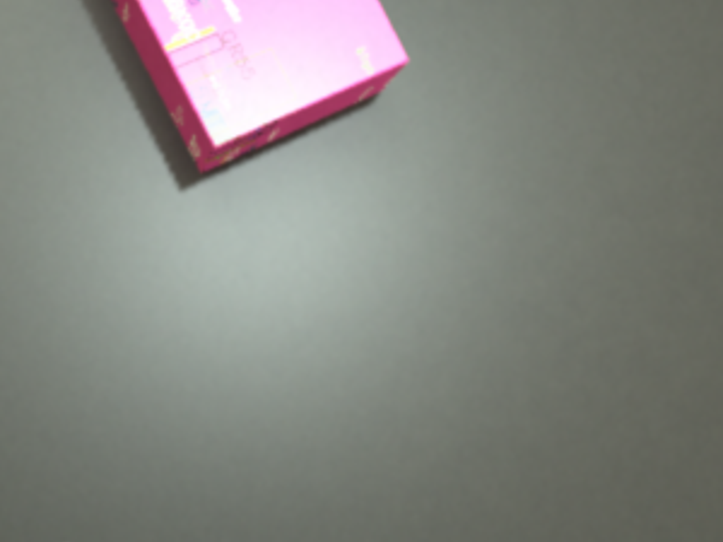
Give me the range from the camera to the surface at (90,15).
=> About 14.5 inches from the camera.
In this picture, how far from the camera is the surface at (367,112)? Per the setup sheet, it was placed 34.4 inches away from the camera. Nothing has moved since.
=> It's 34.4 inches away.
